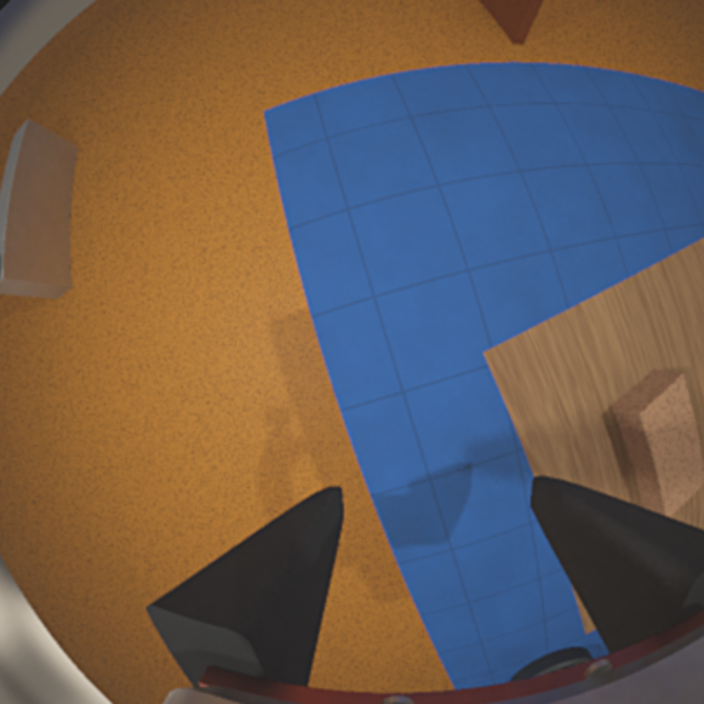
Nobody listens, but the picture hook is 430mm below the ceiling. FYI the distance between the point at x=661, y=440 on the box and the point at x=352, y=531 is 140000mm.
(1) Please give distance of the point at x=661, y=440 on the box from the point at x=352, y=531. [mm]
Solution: 140000mm can't be right. It looks like about 1101mm.
